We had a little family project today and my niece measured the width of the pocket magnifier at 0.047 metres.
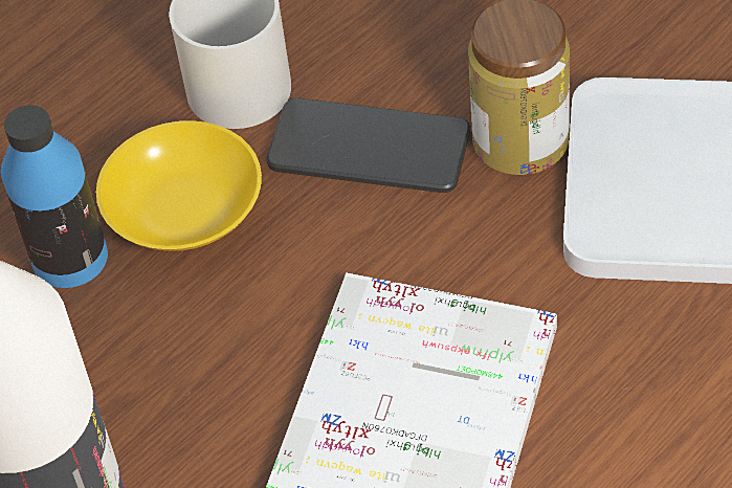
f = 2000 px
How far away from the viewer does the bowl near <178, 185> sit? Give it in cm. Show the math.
True size ≈ 11.8 cm
Edge pixels: (96, 199), (259, 172)
Size in pixels = √((259 − 96)² + (199 − 172)²) = 165 px
Distance from the camera = focal length × true size / size in pixels = 2000 × 11.8 / 165 = 143.0 cm
